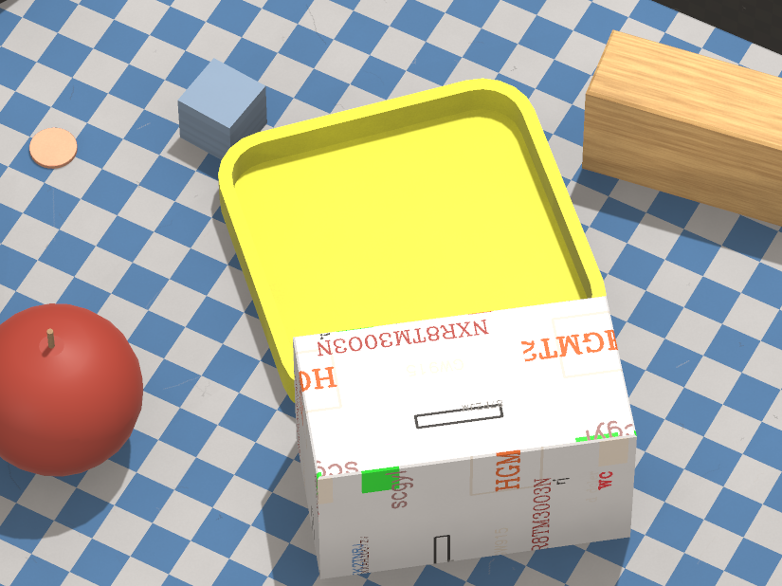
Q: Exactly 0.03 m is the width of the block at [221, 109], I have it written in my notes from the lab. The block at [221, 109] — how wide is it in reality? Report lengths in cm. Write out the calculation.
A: Physical span ≈ 3.0 cm (given)
Answer: 3.0 cm
